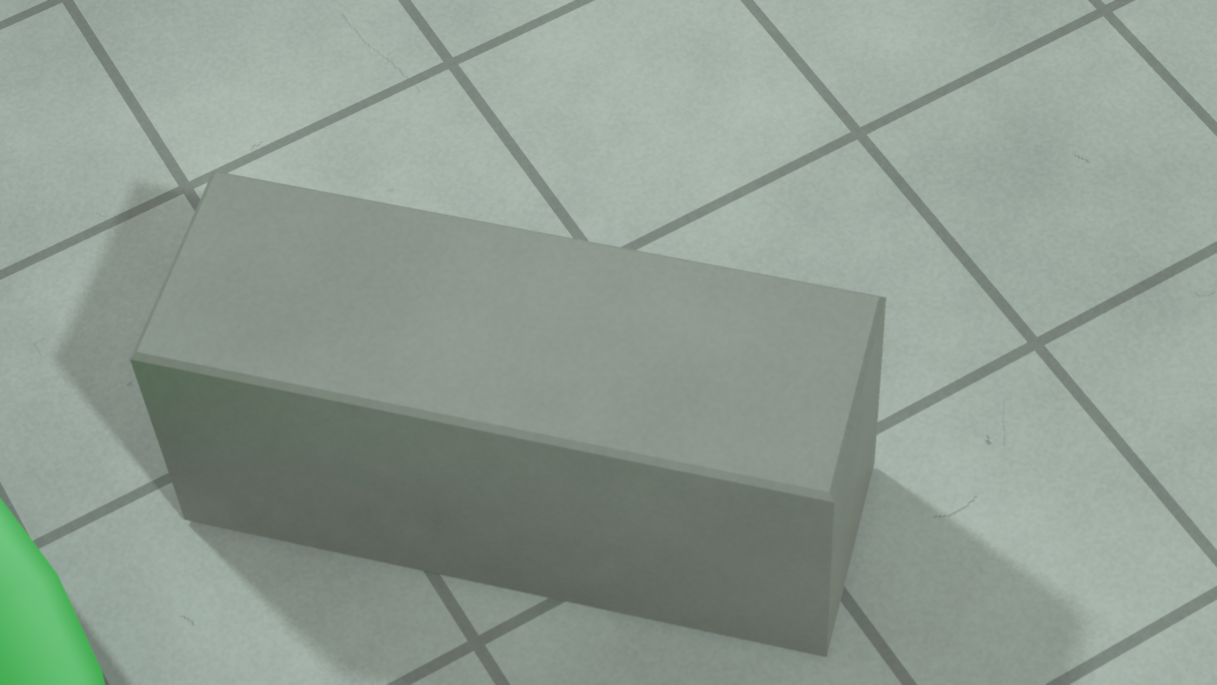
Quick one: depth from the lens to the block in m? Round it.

0.34 m

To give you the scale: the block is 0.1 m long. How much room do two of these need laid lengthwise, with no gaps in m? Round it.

0.2 m

